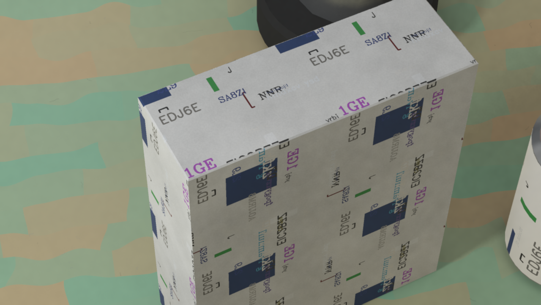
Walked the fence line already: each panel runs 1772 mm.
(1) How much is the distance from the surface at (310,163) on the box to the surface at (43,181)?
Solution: 267 mm
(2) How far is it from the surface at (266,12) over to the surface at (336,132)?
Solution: 283 mm
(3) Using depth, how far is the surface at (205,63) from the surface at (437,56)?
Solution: 293 mm
